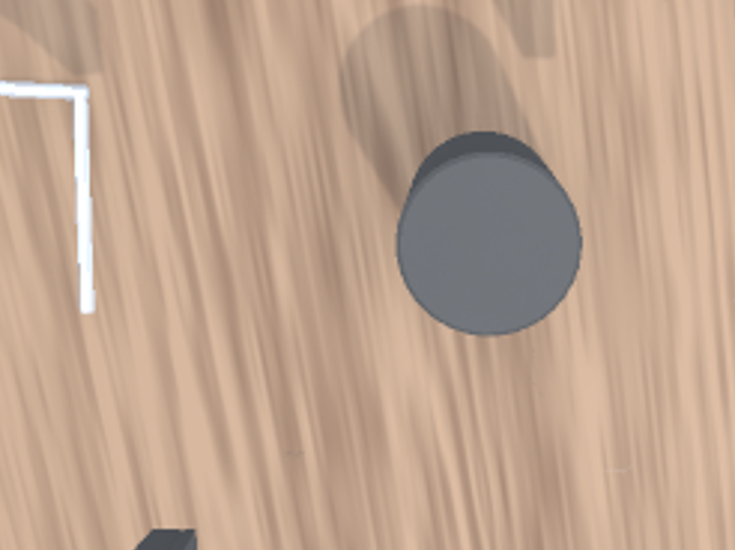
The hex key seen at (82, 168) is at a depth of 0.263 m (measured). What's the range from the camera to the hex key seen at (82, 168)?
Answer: 0.263 m
